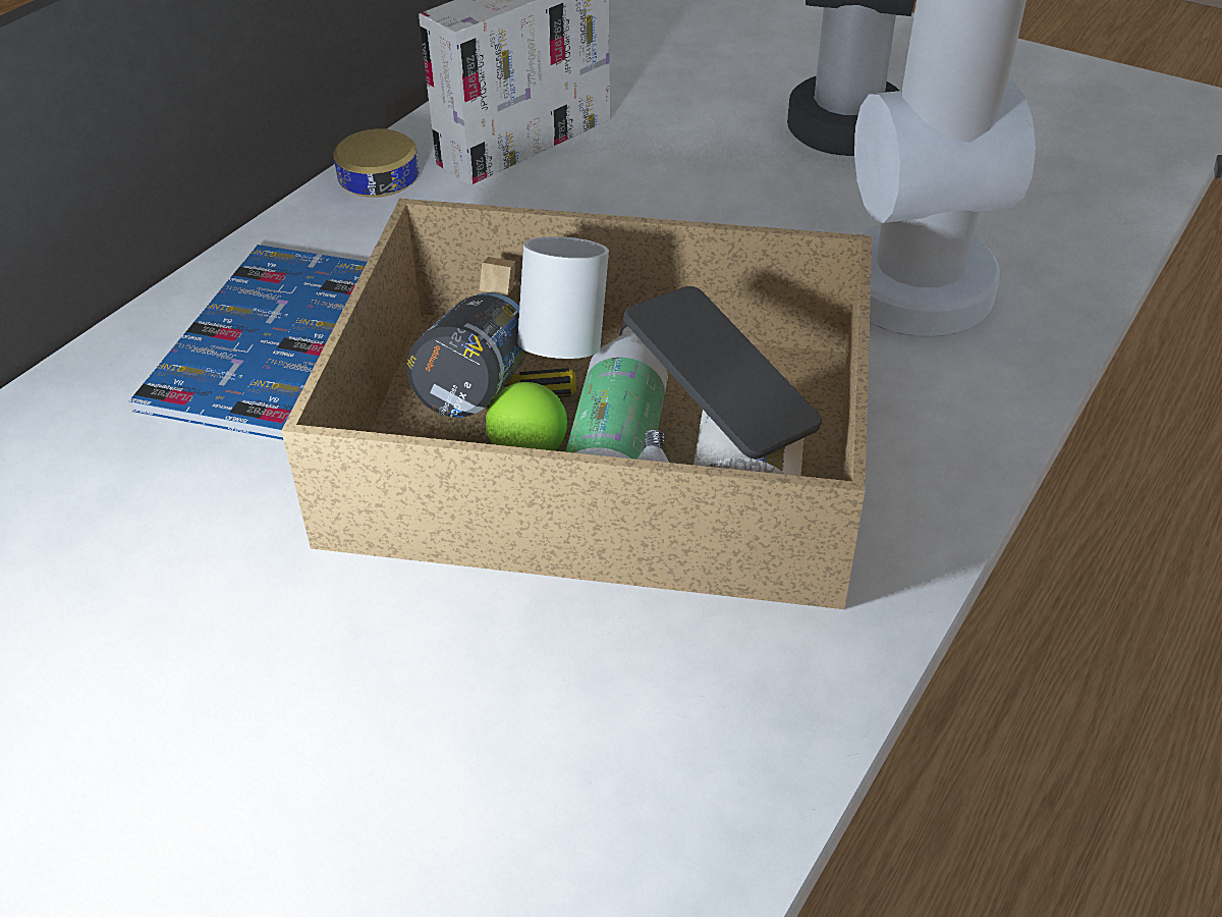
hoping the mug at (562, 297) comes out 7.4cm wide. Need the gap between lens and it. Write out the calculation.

Physical size ≈ 6.5 cm
Opposite edges: (520, 294), (603, 301)
Apparent size = √((603 − 520)² + (301 − 294)²) = 83 px
Focal length ≈ 1310 px
Distance = focal length × physical size ÷ apparent size = 1310 × 6.5 ÷ 83 = 102.6 cm
